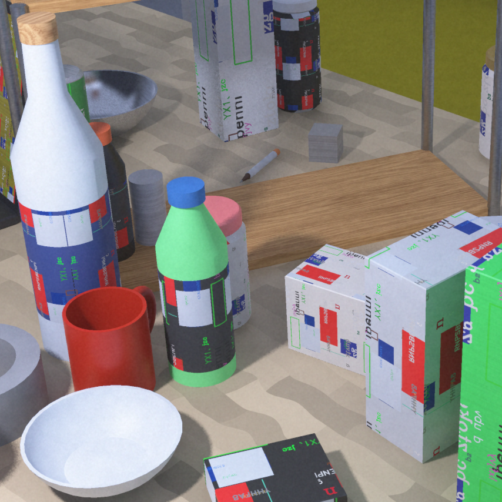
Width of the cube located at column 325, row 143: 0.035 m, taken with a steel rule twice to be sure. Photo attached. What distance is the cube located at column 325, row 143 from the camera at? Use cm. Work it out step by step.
Physical span = 3.5 cm (your figure)
Edges: (308, 143), (342, 143)
Apparent span = 342 - 308 = 34 px
Focal length ≈ 1180 px
Distance = focal length · physical span / apparent span = 1180 · 3.5 / 34 = 121.5 cm
